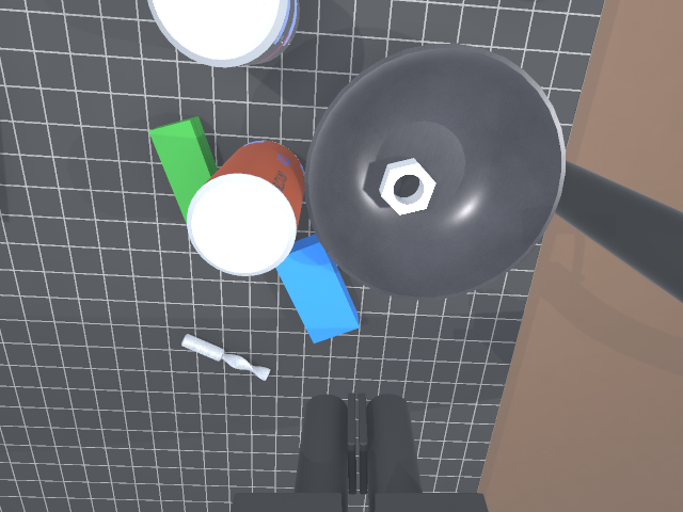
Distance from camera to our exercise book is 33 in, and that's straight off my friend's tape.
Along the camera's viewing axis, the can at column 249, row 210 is 10.7 in out.
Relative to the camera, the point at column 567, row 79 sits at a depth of 14.3 in.
